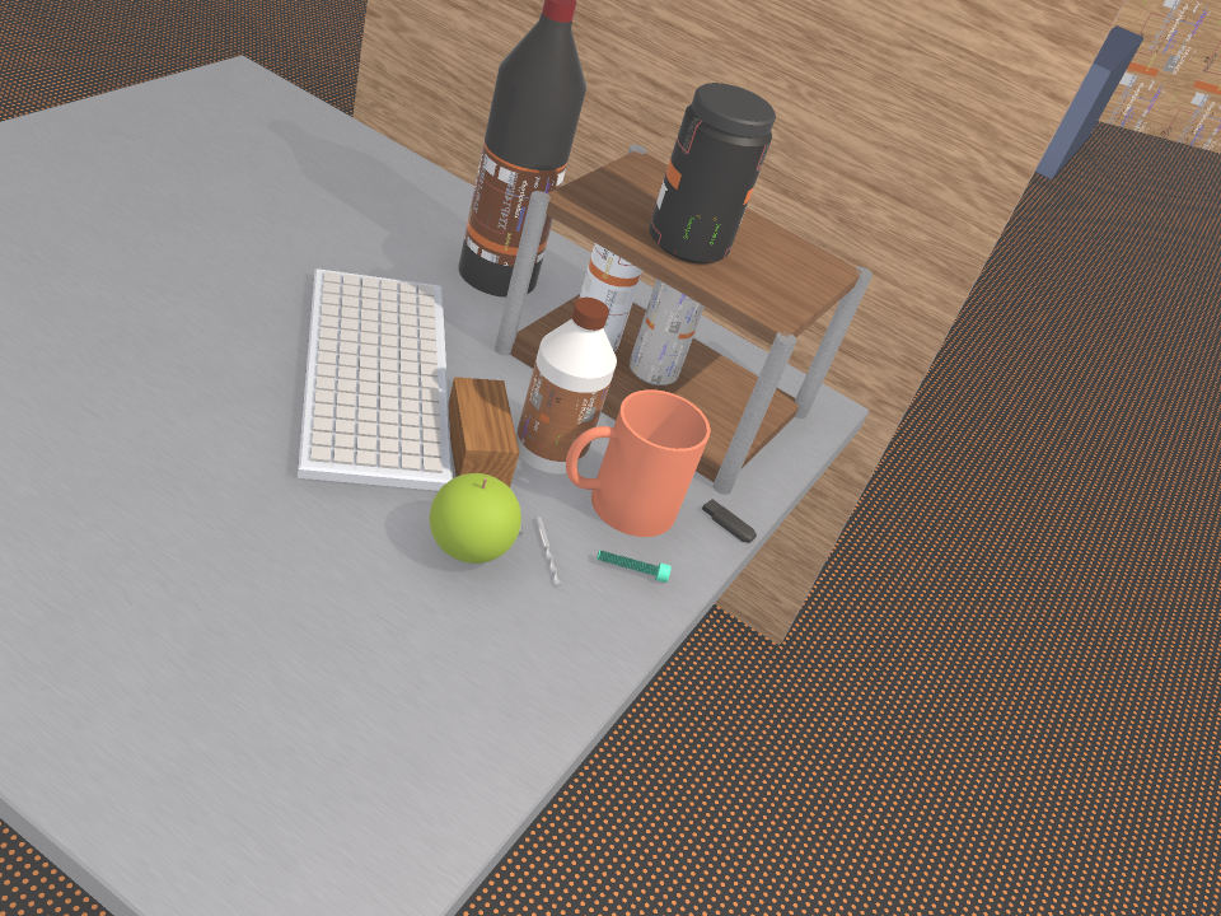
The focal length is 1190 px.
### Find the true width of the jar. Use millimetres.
75

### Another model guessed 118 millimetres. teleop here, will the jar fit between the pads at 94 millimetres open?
yes

